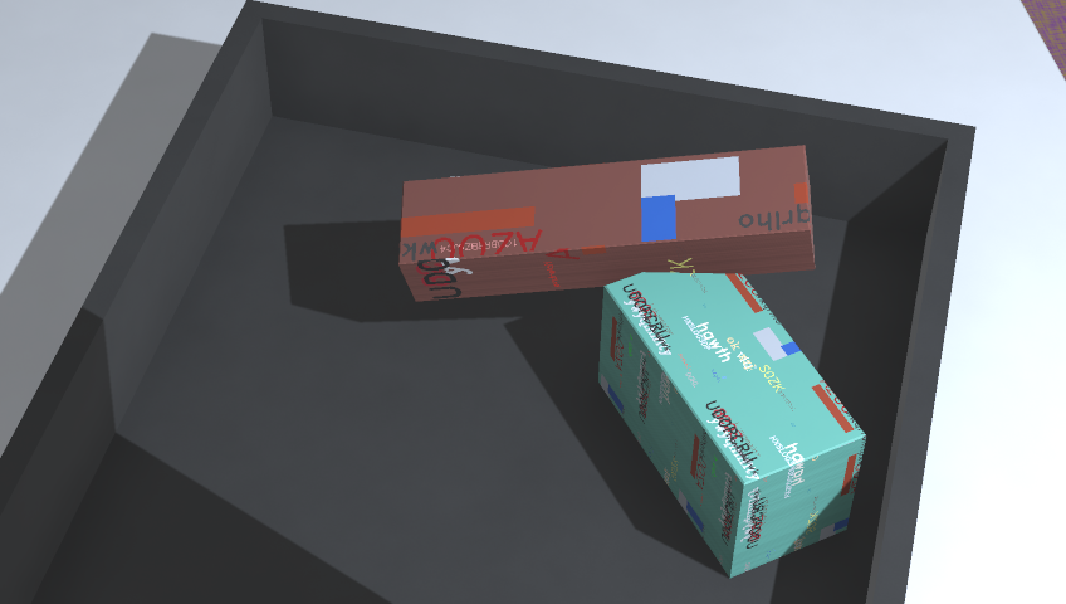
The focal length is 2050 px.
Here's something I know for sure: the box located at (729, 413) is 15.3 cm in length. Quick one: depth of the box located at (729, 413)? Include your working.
Physical size = 15.3 cm (given)
Edges: (641, 273), (820, 540)
Size in pixels = sqrt((820 - 641)**2 + (540 - 273)**2) = 321 px
Distance = focal length * physical size / size in pixels = 2050 * 15.3 / 321 = 97.7 cm
